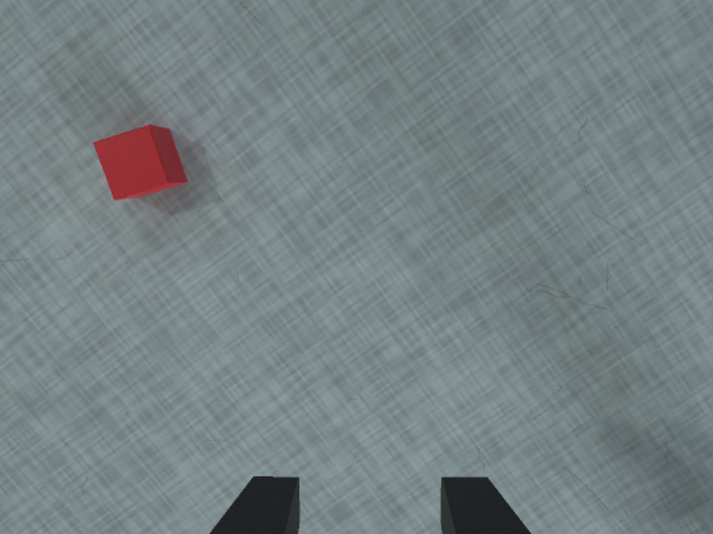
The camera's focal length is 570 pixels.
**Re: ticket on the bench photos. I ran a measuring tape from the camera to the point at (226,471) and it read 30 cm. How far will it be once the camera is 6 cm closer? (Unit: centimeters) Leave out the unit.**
24

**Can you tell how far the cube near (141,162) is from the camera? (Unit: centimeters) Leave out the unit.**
24.8

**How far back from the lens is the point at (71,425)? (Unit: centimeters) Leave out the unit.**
29.7

